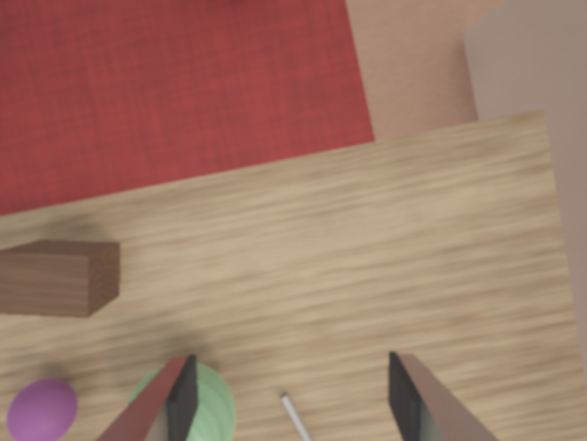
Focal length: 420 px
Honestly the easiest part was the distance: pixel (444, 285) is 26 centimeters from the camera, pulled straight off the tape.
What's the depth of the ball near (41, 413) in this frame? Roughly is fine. 23 centimeters from the camera.
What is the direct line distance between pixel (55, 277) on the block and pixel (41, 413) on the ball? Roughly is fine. 8 centimeters
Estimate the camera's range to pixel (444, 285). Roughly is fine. You said it's 26 centimeters.
